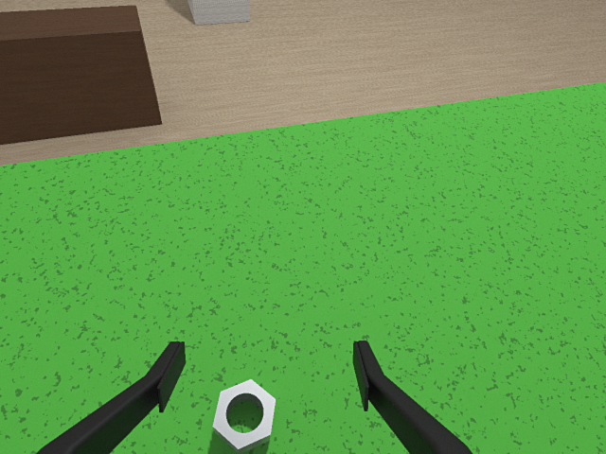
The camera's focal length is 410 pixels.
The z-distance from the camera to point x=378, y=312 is 233 mm.
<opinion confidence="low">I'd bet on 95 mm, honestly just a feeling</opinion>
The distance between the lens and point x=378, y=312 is 233 mm.
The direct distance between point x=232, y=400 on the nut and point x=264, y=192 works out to 141 mm.
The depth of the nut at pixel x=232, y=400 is 187 mm.
